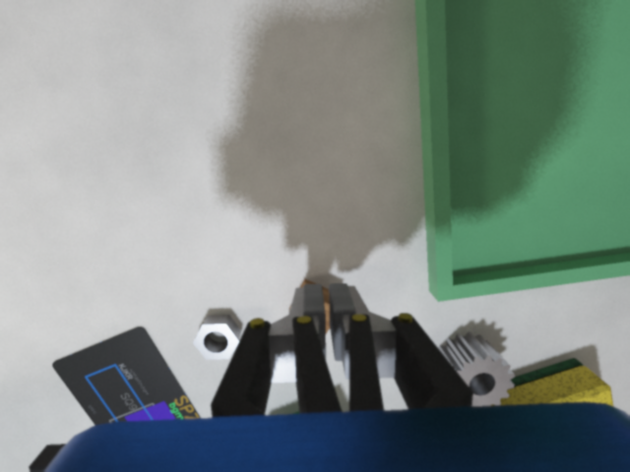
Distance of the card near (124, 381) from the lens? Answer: Approximately 193 millimetres.
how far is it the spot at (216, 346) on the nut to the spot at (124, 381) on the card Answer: Just about 55 millimetres.
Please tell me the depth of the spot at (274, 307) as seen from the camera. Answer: About 186 millimetres from the camera.
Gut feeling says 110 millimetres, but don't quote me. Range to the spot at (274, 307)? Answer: Roughly 186 millimetres.
